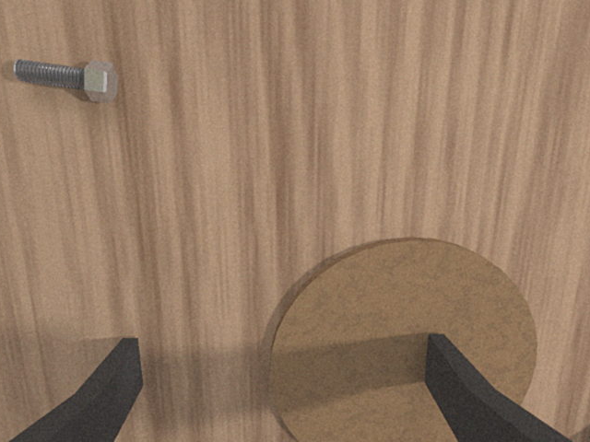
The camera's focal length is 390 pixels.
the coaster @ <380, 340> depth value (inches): 5.3
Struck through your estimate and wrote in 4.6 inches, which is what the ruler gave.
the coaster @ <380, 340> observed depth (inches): 4.6
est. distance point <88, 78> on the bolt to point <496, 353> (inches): 5.3
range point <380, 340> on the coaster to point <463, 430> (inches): 1.2
